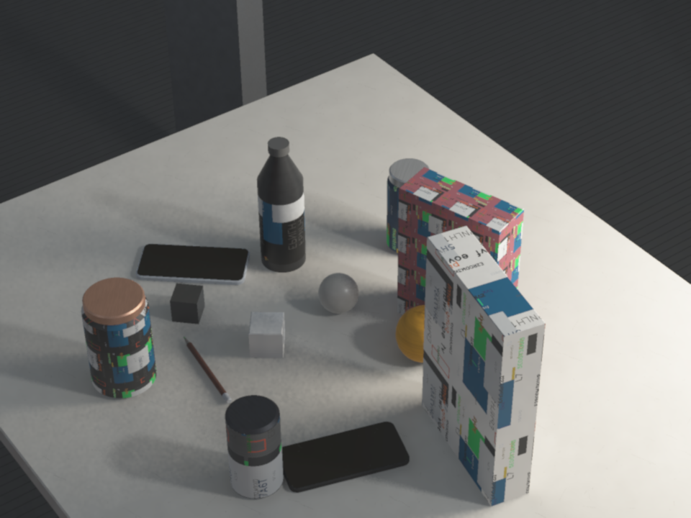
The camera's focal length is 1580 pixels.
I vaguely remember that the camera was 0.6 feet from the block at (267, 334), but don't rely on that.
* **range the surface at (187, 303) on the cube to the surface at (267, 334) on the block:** 0.4 feet.
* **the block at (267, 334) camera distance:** 6.9 feet.
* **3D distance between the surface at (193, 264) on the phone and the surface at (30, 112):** 6.5 feet.
